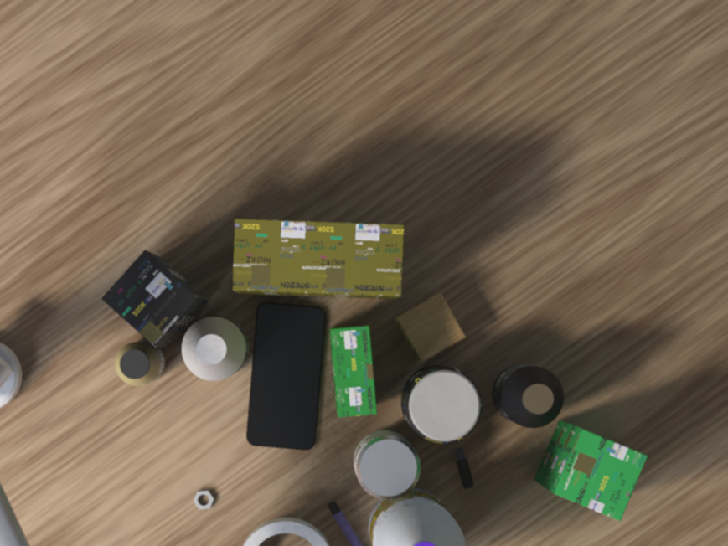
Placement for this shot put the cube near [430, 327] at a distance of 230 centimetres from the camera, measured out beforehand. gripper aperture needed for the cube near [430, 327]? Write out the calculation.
Depth ≈ 230.0 cm (as stated)
Opposite edges: (407, 340), (452, 314)
Apparent size = √((452 - 407)² + (340 - 314)²) = 52 px
Focal length ≈ 2170 px
Actual size = depth · apparent size / focal length = 230.0 · 52 / 2170 = 5.5 cm
